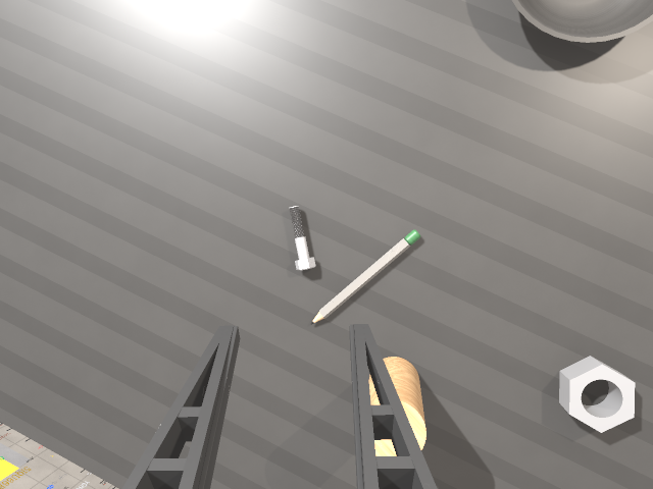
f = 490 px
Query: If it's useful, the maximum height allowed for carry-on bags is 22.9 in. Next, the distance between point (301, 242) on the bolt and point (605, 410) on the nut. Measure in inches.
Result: 9
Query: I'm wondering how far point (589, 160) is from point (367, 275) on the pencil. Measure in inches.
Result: 6.5
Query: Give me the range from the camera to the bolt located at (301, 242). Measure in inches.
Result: 13.5
